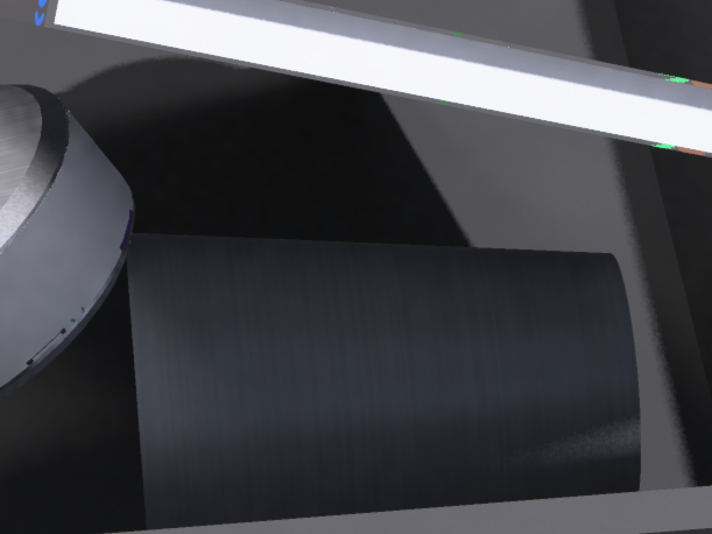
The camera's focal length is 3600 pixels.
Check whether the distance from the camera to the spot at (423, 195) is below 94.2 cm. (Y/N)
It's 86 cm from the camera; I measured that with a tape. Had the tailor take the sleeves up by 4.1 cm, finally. Y
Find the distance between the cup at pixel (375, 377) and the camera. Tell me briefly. Depth: 71.8 cm.
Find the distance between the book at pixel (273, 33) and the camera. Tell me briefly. 66.5 cm.
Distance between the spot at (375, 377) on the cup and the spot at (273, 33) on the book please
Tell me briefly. I get 8.6 cm.
